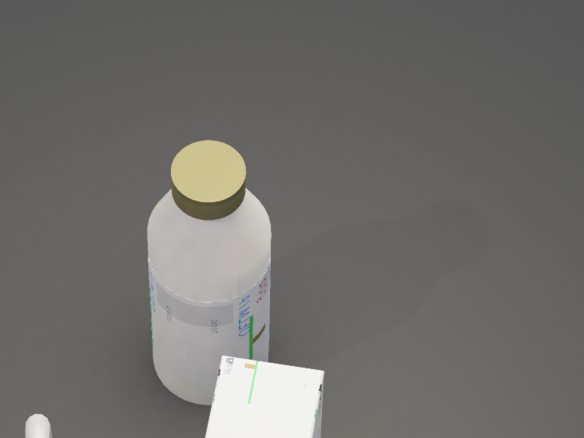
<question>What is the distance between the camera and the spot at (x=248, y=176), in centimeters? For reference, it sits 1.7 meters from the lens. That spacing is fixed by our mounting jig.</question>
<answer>No need to estimate: it's 170 centimeters.</answer>
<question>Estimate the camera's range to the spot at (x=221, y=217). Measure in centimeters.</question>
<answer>The depth is 147.4 centimeters.</answer>
